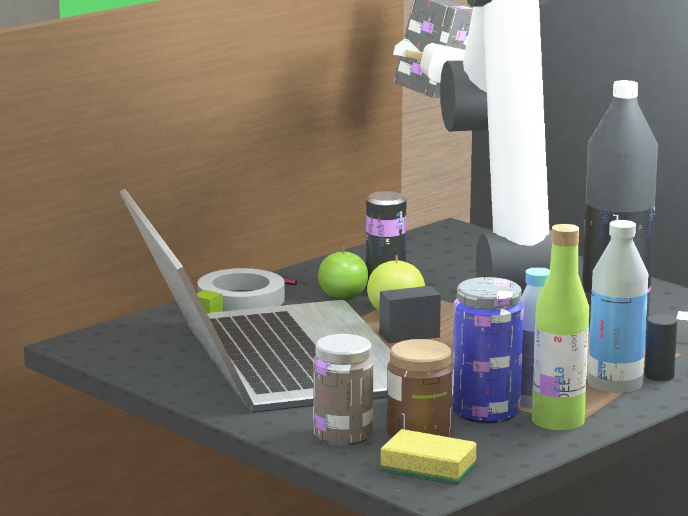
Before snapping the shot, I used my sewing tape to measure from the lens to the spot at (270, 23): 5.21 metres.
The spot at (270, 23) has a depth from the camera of 5.21 metres.
